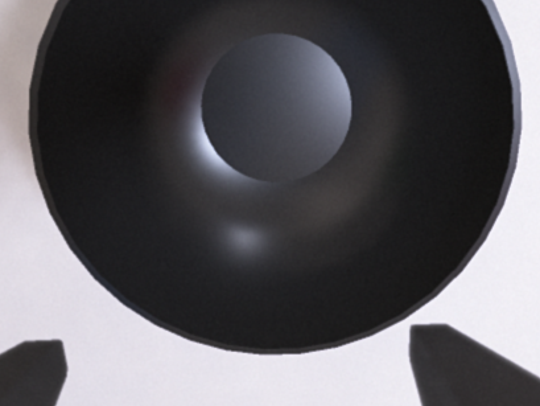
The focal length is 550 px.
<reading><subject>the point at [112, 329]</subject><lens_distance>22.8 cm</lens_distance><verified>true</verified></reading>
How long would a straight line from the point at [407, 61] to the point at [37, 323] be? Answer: 17.4 cm.
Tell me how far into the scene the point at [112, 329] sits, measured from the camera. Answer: 22.8 cm.
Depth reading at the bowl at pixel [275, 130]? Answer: 19.5 cm.
